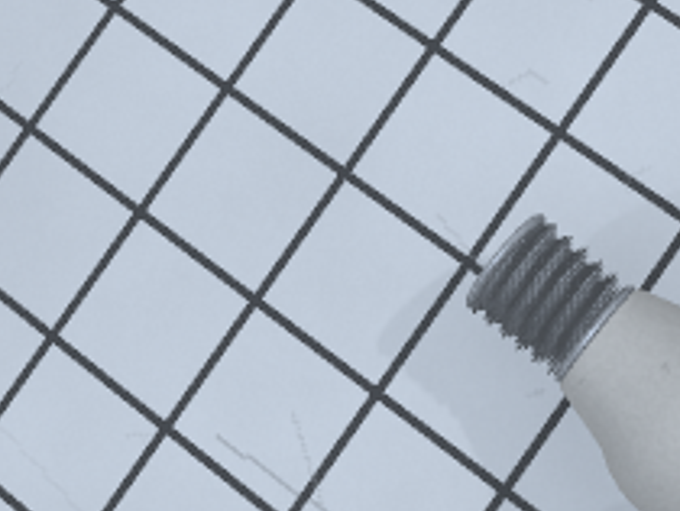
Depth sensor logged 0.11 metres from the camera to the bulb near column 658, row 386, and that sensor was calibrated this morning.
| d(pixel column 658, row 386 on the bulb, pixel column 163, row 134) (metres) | 0.06 |
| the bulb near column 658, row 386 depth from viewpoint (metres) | 0.11 |
